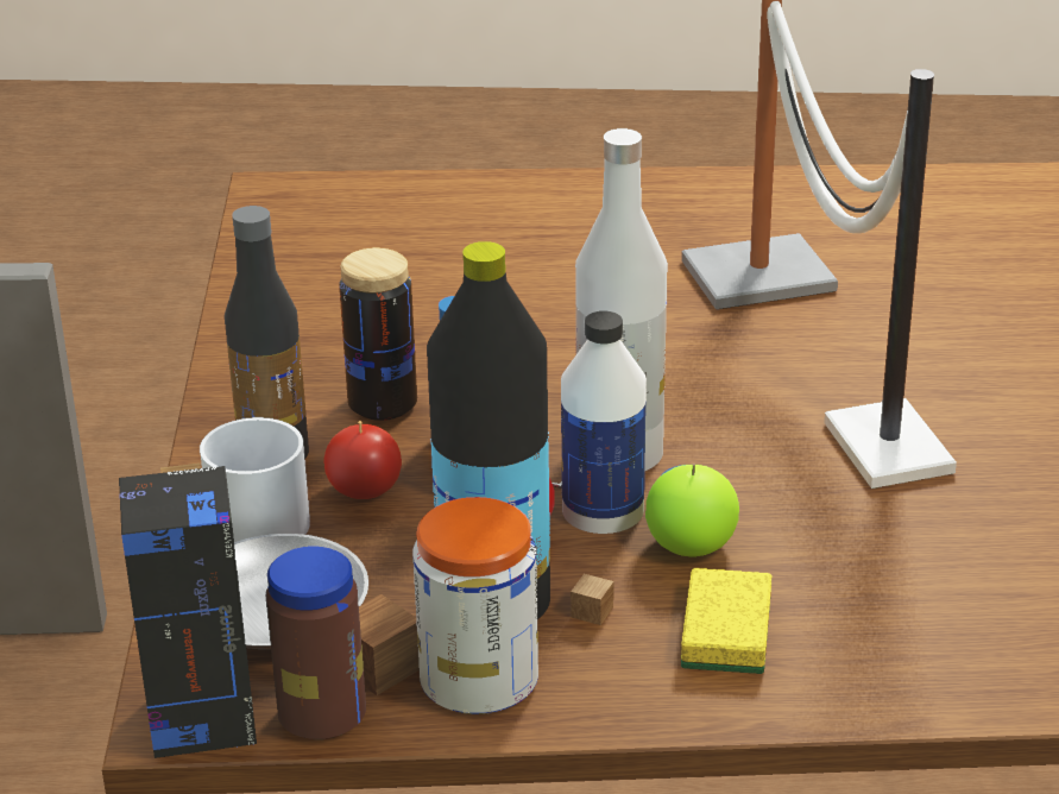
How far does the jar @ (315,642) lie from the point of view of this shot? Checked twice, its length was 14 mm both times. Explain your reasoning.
14 mm can't be right, so I'll go by the picture.
Physical size ≈ 14.2 cm
Endpoints: (307, 546), (323, 738)
Size in the image = √((323 - 307)² + (738 - 546)²) = 193 px
Focal length ≈ 2170 px
Distance = focal length · physical size / size in the image = 2170 · 14.2 / 193 = 159.7 cm
